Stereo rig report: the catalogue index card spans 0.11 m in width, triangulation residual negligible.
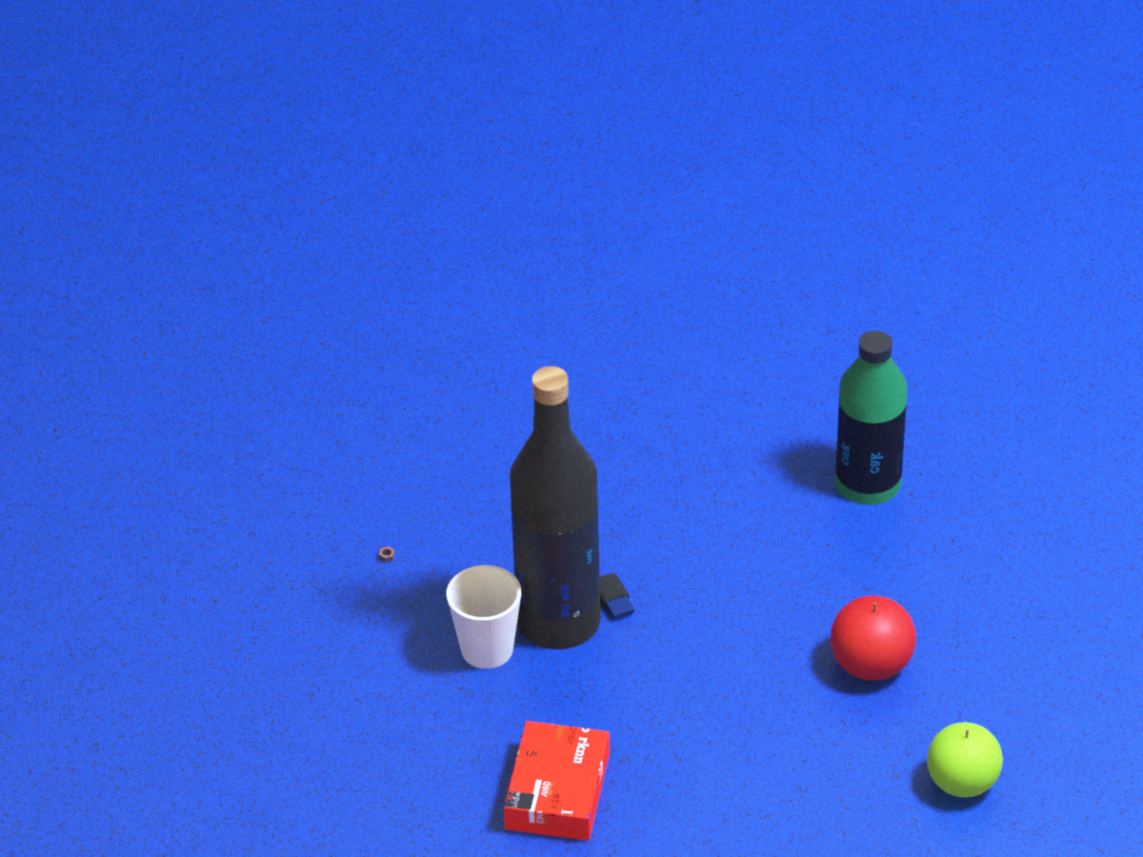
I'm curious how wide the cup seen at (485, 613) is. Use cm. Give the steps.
Distance from the camera ≈ 317.0 cm
Opposite edges: (452, 617), (516, 617)
Apparent size = 516 - 452 = 64 px
Focal length ≈ 3610 px
Real size = distance from the camera * apparent size / focal length = 317.0 * 64 / 3610 = 5.6 cm
